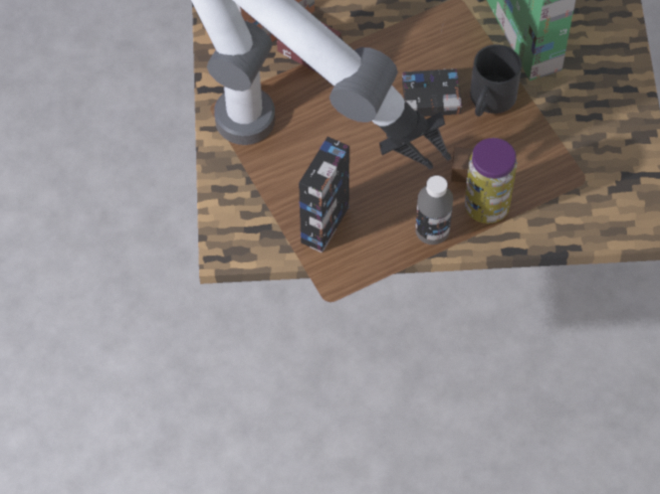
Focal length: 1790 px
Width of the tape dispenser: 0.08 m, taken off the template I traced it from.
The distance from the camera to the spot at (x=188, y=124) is 3.92 m.
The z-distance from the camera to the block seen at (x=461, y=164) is 2.84 m.
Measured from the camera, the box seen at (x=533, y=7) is 2.83 m away.
